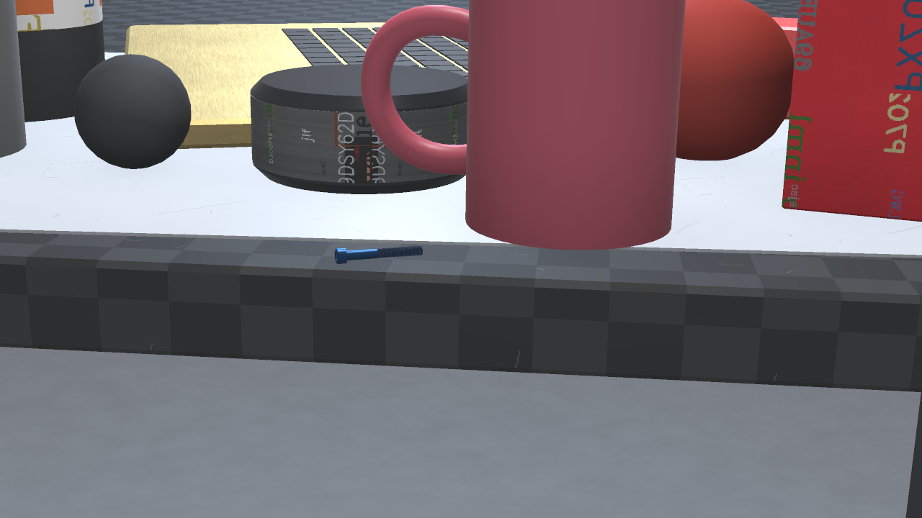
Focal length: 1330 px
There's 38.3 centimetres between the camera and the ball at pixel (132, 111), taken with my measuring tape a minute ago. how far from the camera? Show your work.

Distance = 38.3 cm (as stated)
Answer: 38.3 cm
